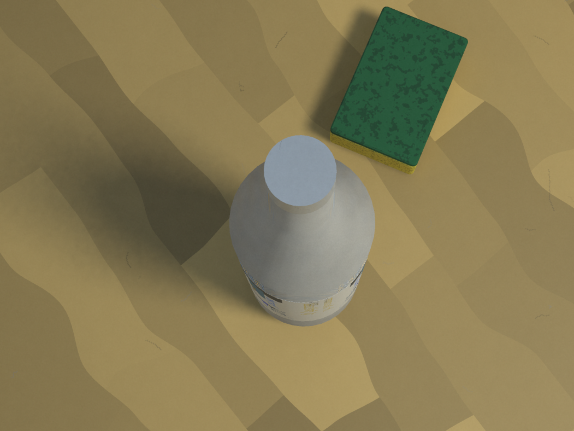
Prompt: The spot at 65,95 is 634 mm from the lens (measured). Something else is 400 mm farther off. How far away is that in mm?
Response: 1034

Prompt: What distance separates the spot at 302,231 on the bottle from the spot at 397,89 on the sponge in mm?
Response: 222

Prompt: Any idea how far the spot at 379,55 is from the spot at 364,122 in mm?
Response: 42

